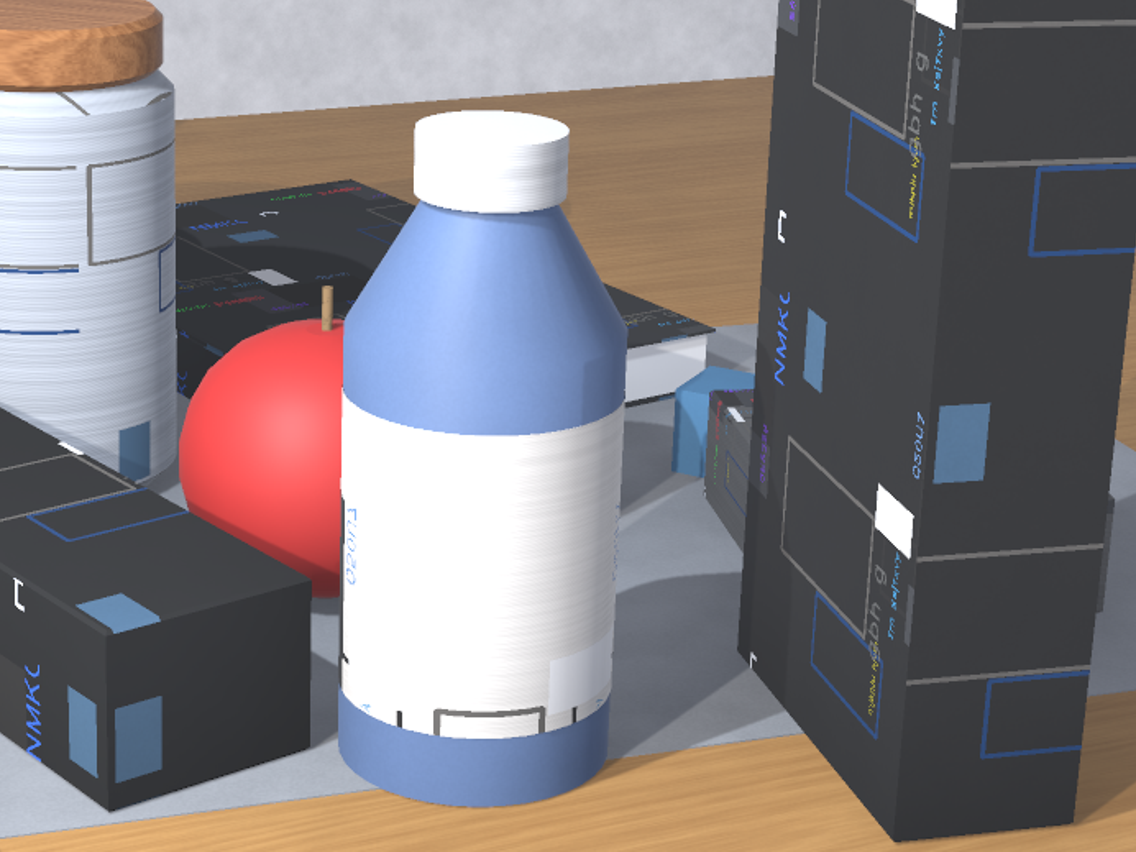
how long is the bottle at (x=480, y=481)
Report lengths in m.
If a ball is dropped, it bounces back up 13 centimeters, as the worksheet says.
0.138
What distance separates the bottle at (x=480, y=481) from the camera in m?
0.518
